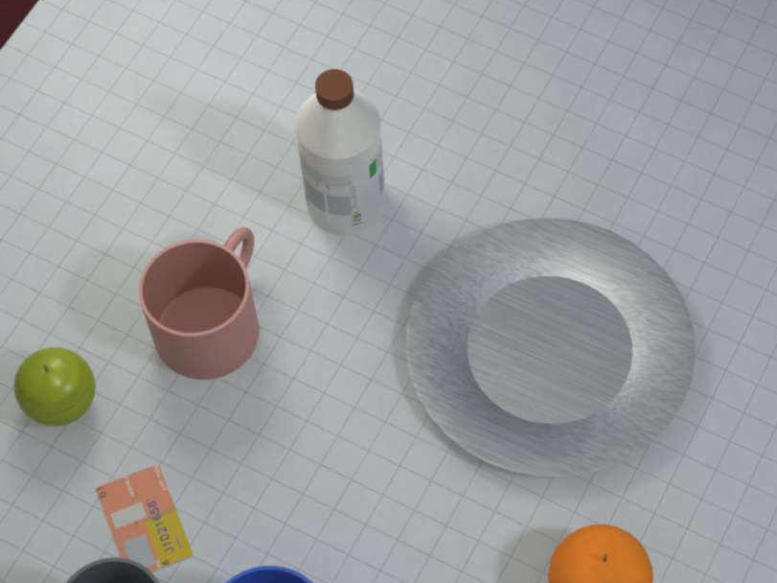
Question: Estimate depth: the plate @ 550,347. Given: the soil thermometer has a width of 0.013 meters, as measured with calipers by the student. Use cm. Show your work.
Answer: Actual span: about 24.1 cm
Opposite edges: (406, 347), (694, 347)
Span in pixels = 694 - 406 = 288 px
Focal length: about 1720 px
Depth = focal length * actual span / span in pixels = 1720 * 24.1 / 288 = 143.9 cm
